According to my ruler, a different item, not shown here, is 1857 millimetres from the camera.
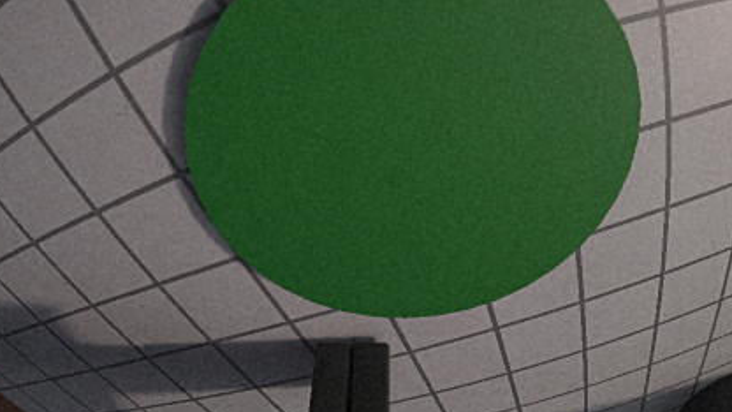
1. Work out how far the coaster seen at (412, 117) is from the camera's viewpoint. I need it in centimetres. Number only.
8.5
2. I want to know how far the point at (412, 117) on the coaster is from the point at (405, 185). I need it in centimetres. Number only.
1.5
